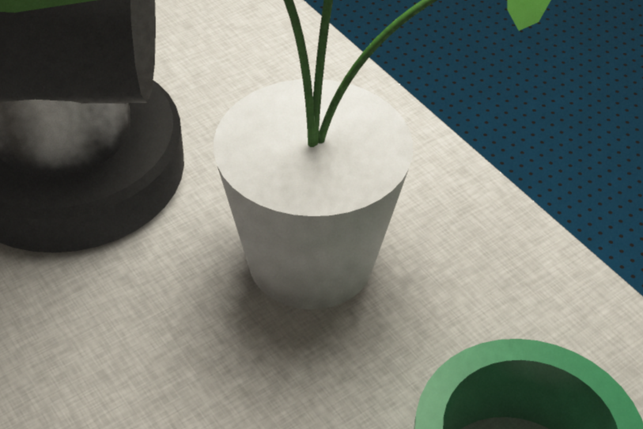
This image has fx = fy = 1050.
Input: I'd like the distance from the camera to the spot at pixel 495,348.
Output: ~48.2 centimetres.
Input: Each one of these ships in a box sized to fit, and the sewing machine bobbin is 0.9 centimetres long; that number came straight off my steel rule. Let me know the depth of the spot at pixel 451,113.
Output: ~176.4 centimetres.
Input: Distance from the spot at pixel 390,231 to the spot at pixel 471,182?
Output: ~6.4 centimetres.
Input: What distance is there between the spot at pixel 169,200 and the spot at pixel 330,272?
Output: ~12.5 centimetres.
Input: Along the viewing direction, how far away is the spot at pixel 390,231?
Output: ~59.5 centimetres.
